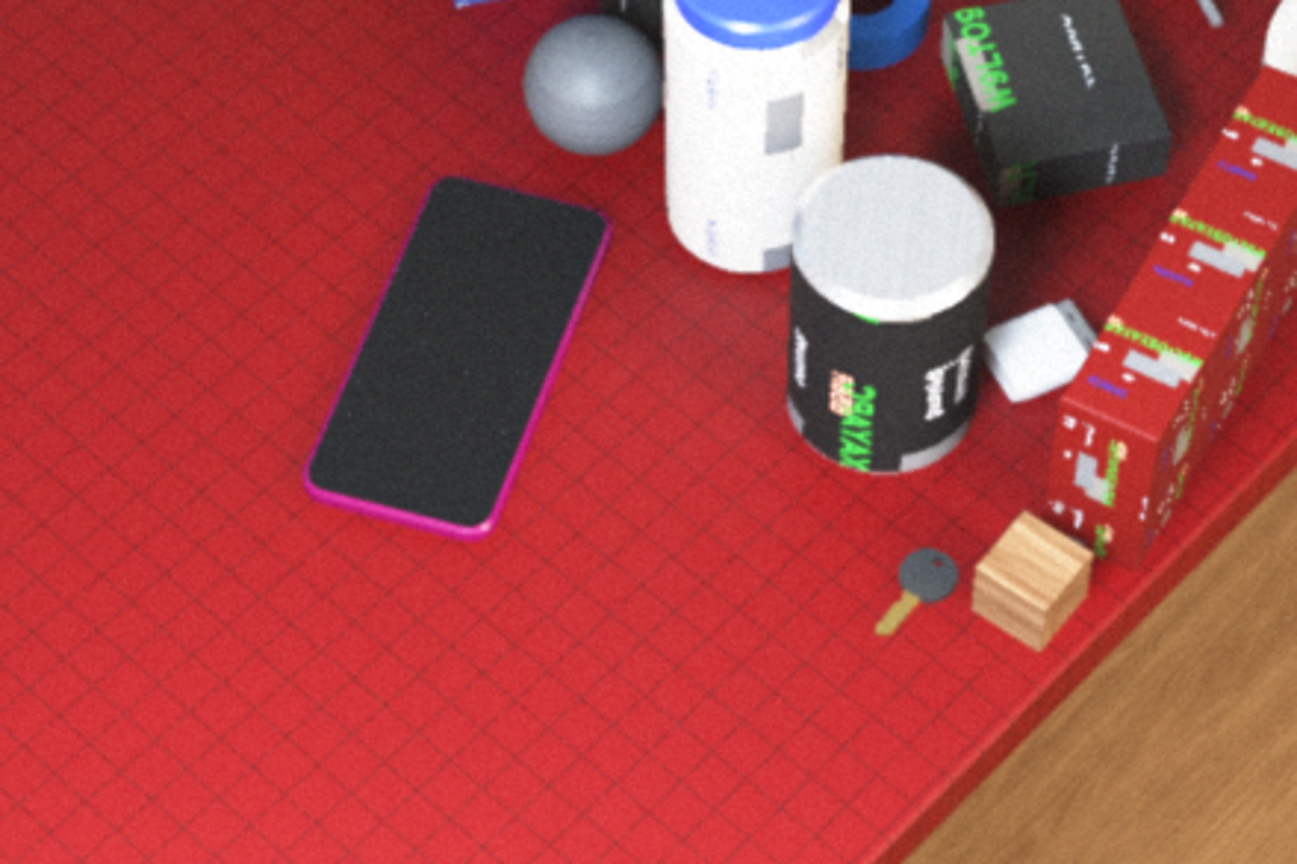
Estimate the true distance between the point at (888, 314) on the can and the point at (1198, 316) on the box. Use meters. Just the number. 0.12
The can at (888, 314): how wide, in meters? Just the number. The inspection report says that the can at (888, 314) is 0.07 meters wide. 0.07
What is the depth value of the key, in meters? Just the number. 1.35
